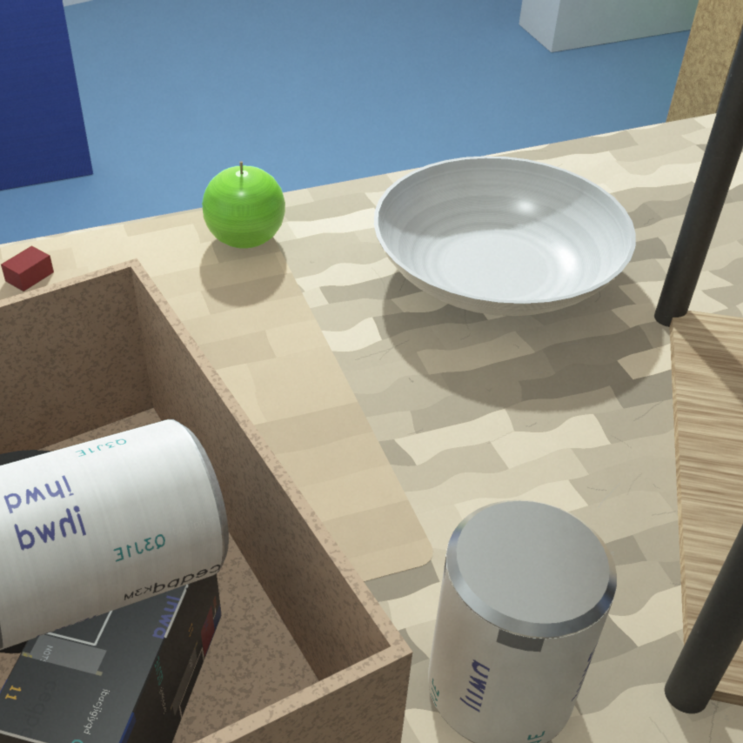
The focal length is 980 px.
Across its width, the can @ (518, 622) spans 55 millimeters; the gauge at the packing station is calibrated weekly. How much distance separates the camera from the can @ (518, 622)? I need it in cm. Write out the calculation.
Real span = 5.5 cm, as given
Edge pixels: (439, 600), (593, 651)
Apparent span = √((593 − 439)² + (651 − 600)²) = 162 px
Distance from the camera = focal length × real span / apparent span = 980 × 5.5 / 162 = 33.3 cm
